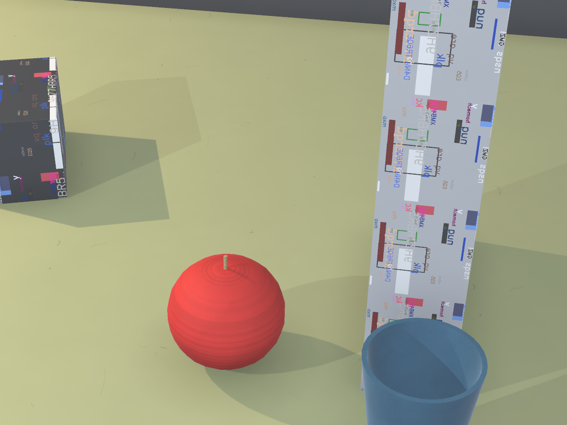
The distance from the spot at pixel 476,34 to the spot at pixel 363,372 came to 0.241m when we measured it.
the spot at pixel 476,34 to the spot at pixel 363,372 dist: 0.241m.
